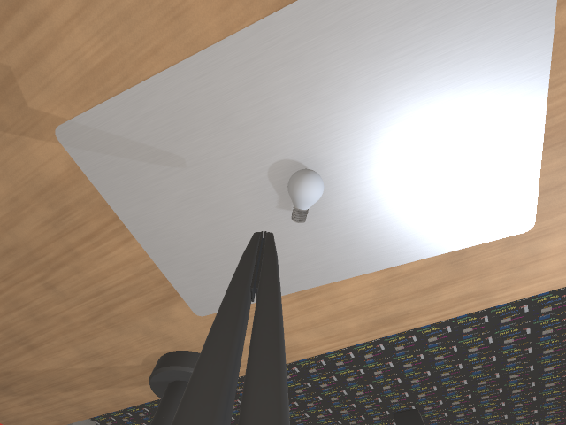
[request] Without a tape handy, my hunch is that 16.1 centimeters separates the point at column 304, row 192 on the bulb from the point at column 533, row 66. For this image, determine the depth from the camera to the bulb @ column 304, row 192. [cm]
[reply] About 15.3 centimeters.
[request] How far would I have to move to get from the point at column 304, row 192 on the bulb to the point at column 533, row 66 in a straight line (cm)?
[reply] Around 16 centimeters, point to point.
